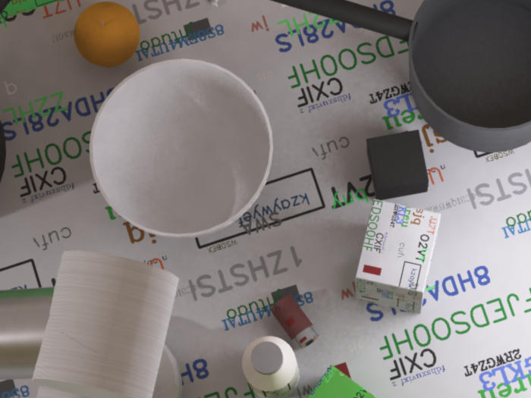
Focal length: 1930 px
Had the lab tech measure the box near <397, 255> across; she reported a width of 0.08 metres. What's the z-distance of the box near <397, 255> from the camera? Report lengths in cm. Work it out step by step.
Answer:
Actual size ≈ 8.0 cm (your figure)
Opposite edges: (362, 248), (431, 263)
Size in the image = sqrt((431 - 362)^2 + (263 - 248)^2) = 71 px
Distance = focal length * actual size / size in the image = 1930 * 8.0 / 71 = 217.5 cm
